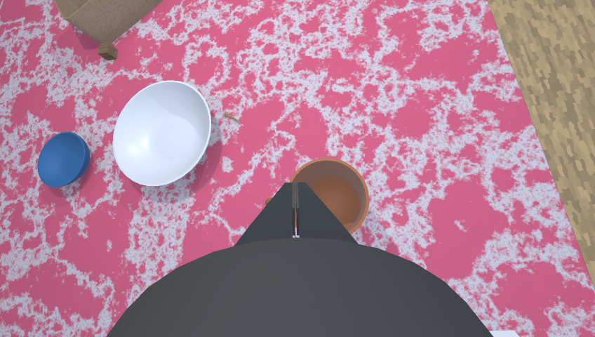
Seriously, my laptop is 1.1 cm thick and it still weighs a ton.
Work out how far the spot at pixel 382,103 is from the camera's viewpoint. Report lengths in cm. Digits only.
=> 38.5
